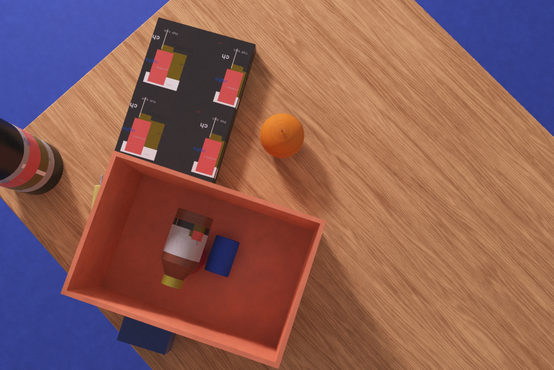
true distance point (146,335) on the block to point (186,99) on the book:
0.368 m
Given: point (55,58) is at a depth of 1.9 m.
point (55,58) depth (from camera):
1.9 m
